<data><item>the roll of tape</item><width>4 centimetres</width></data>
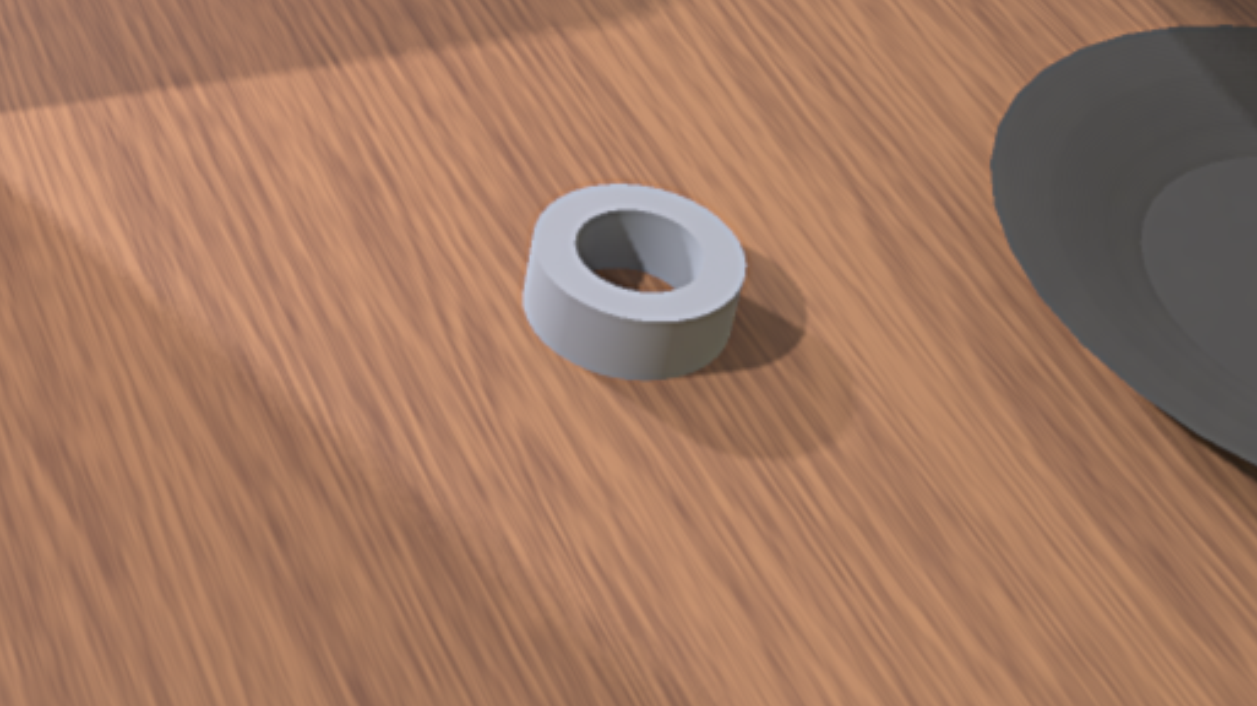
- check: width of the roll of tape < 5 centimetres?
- yes
